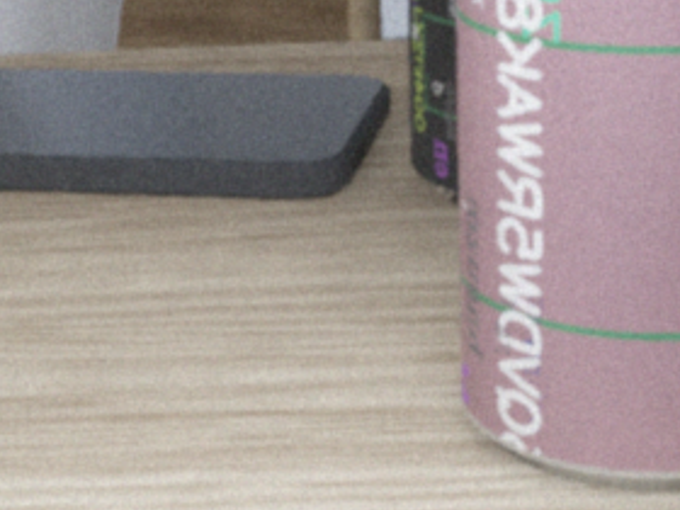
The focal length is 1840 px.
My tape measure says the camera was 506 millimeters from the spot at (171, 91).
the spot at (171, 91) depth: 506 millimeters
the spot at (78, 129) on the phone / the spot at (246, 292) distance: 105 millimeters
